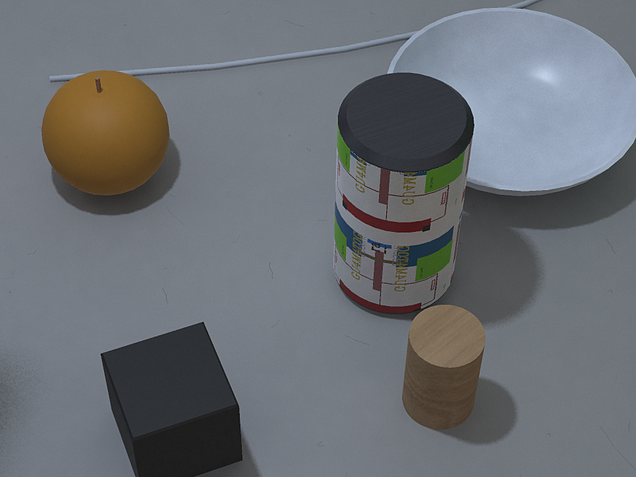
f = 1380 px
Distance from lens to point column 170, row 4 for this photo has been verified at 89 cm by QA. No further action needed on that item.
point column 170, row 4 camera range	89 cm.
